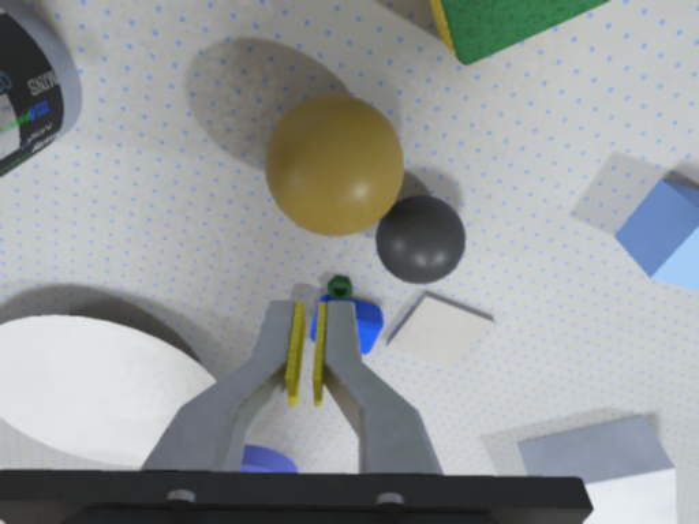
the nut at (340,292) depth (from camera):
10 in
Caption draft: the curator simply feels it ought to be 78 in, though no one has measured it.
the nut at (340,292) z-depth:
10 in
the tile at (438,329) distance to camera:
10 in
